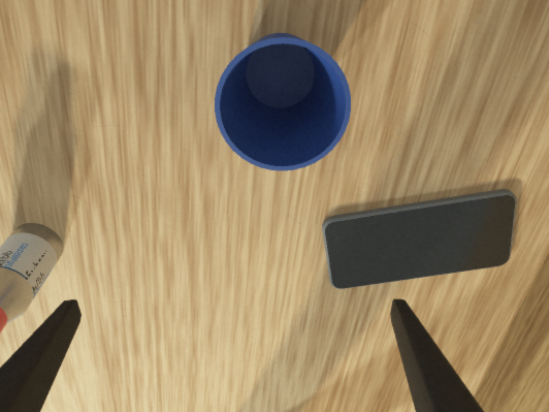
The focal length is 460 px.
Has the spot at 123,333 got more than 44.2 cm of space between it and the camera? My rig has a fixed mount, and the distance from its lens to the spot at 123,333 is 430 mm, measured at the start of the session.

No.

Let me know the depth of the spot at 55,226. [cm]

37 cm.

